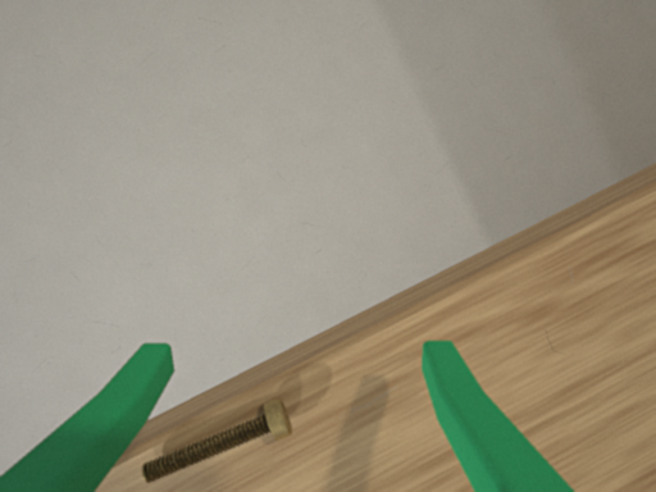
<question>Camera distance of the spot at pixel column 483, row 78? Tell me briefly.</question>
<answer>Depth: 841mm.</answer>
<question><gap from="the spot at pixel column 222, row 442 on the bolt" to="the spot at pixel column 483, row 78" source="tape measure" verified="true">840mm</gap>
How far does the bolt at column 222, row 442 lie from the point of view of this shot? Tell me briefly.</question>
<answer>138mm.</answer>
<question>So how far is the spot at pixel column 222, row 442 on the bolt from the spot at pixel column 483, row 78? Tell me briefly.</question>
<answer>According to the information above, 840mm.</answer>
